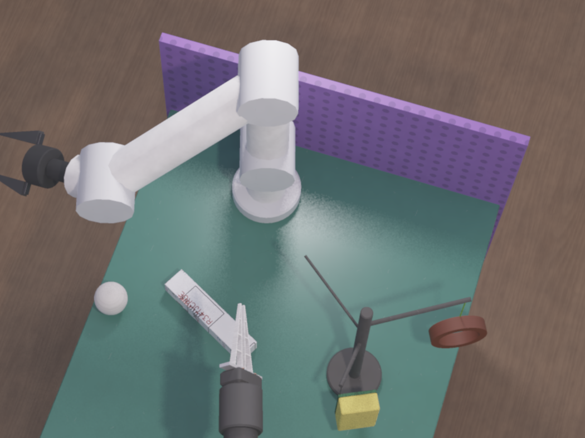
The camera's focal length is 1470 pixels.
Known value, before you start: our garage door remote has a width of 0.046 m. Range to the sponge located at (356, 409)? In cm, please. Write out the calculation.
True size ≈ 8.2 cm
Endpoints: (335, 413), (379, 407)
Size in the image = sqrt((379 - 335)^2 + (413 - 407)^2) = 44 px
Distance = focal length * true size / size in the image = 1470 * 8.2 / 44 = 274.0 cm
